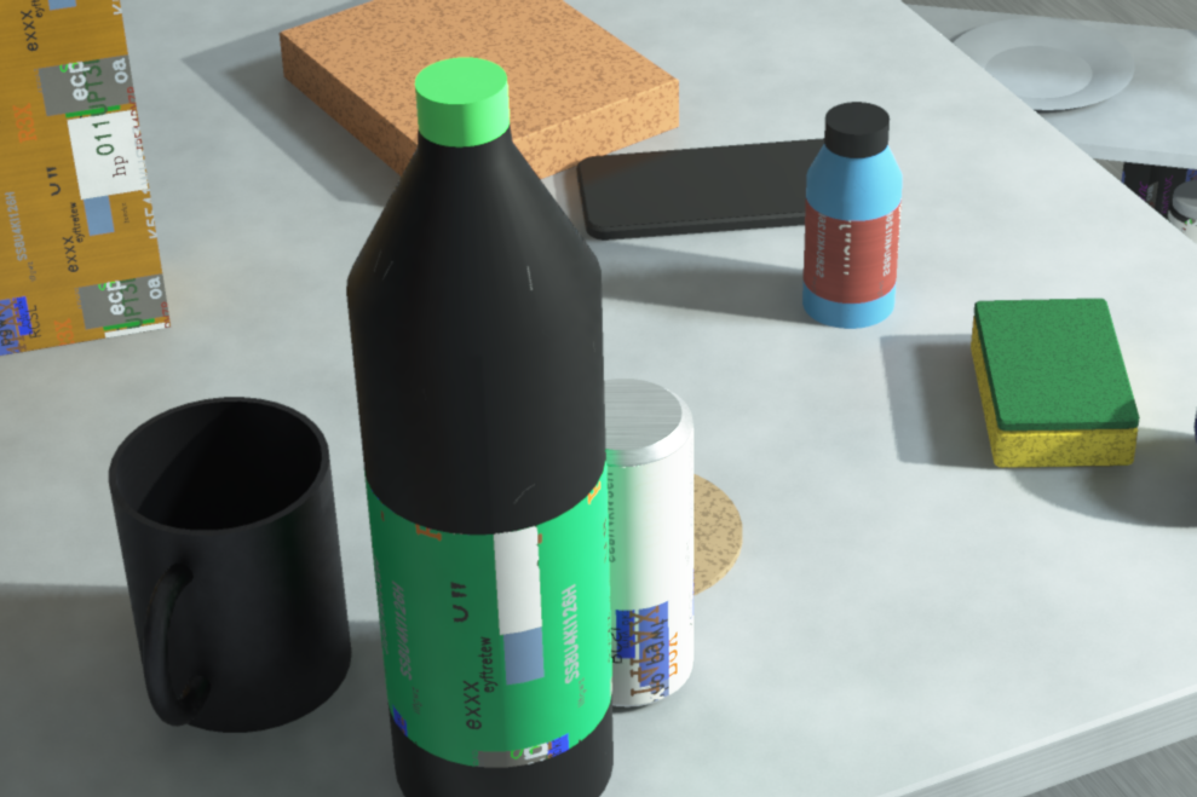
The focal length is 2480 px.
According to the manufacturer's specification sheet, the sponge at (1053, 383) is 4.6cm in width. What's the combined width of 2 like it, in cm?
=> 9.2 cm
